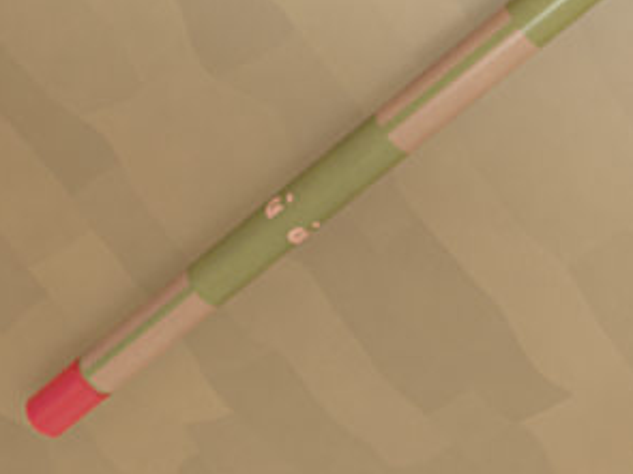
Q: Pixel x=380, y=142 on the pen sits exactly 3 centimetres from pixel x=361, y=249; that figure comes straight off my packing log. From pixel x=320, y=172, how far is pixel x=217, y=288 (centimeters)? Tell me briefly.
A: 3 centimetres
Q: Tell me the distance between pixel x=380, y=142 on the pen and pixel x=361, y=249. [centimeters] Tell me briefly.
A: 3 centimetres, as you mentioned.
